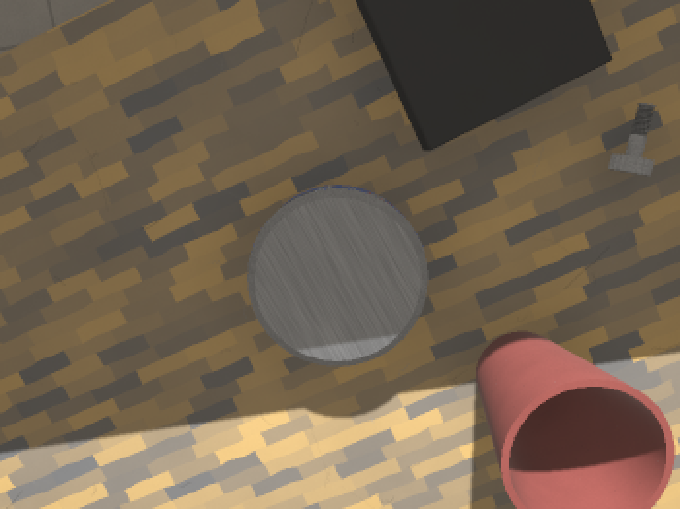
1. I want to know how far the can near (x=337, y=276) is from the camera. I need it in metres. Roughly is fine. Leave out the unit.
0.32
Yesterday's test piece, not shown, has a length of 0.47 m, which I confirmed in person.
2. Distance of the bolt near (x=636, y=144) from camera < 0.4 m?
Yep.
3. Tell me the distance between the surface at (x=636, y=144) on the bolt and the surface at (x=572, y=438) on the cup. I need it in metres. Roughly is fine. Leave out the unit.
0.14
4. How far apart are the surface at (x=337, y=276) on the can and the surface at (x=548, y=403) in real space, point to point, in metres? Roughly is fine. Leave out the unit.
0.14
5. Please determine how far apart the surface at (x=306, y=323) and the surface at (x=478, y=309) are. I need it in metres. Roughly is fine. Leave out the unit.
0.09
